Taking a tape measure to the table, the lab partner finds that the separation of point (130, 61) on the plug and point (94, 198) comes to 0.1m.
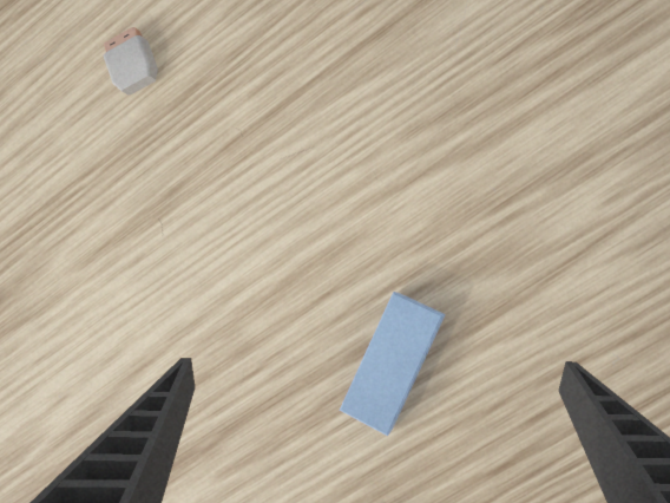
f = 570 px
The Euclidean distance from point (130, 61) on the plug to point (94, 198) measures 0.1m.
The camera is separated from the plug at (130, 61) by 0.401m.
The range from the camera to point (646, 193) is 0.321m.
